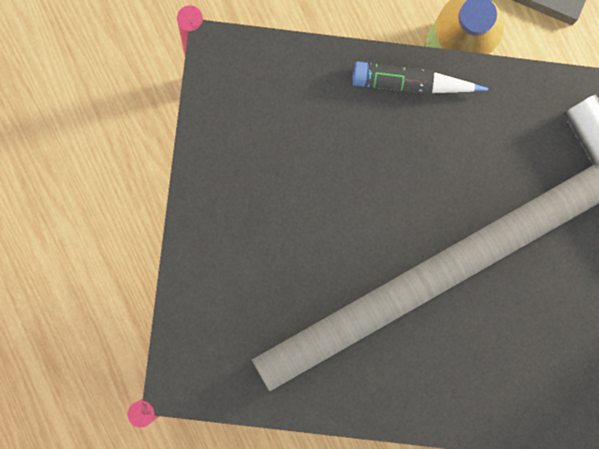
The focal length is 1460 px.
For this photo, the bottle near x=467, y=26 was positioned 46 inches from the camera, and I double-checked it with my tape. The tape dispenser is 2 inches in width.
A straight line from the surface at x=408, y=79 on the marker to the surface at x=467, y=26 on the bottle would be 6.6 inches long.
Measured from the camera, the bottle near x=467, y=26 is 46 inches away.
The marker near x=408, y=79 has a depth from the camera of 40.2 inches.
